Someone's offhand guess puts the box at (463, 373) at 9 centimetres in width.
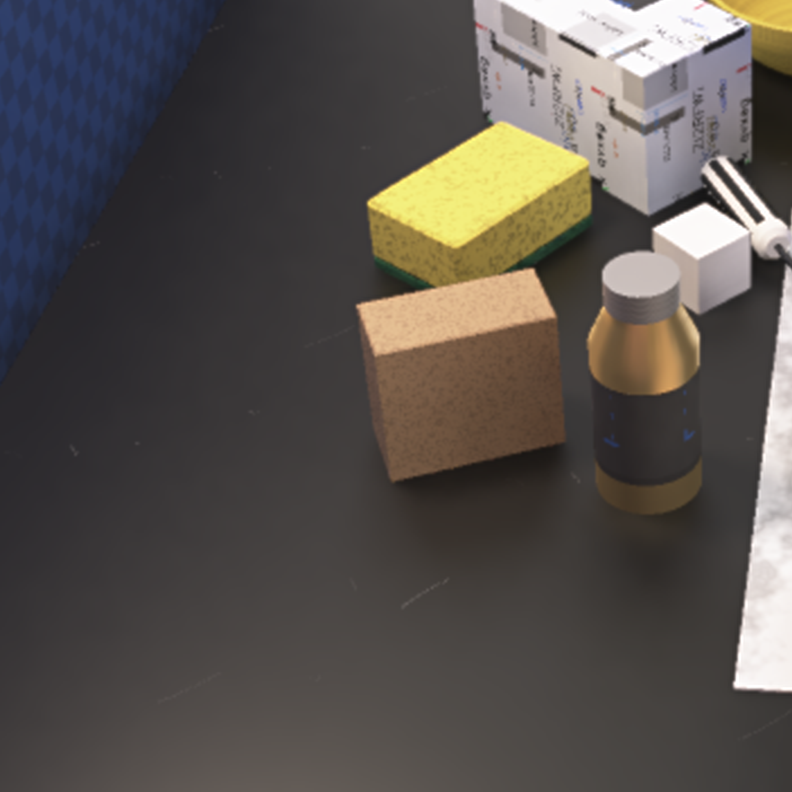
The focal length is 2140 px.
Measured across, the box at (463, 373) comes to 8 centimetres.
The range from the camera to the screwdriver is 100 centimetres.
